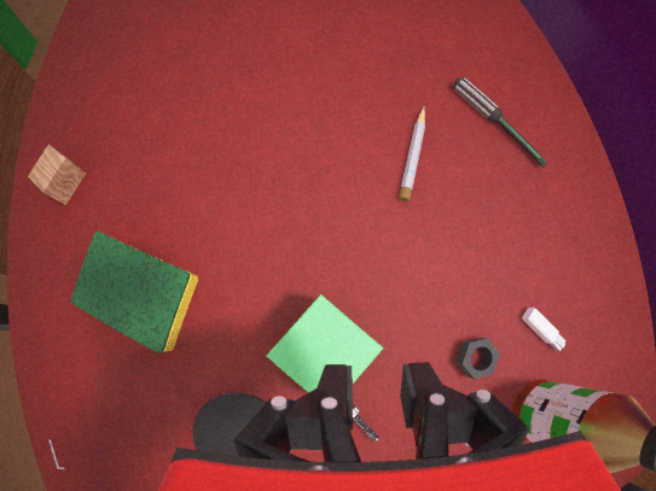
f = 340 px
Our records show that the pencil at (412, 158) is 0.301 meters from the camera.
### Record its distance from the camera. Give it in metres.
0.301 meters

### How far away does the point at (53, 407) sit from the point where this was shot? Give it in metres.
approx. 0.248 meters

